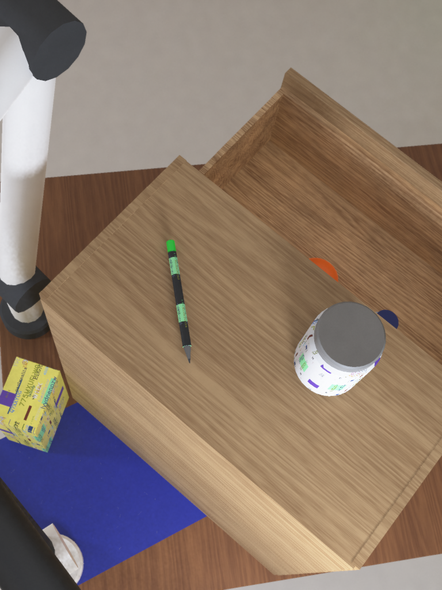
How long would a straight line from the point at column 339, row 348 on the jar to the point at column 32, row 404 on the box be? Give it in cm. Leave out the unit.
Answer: 54
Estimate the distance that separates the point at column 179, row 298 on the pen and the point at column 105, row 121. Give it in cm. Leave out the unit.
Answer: 173.7
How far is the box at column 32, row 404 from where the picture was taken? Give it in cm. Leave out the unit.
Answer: 113.5
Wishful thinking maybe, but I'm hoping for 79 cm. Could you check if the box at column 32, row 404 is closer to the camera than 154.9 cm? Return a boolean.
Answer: True
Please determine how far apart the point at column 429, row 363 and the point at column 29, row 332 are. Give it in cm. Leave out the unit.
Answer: 69.5
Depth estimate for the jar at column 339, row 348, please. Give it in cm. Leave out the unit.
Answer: 76.5
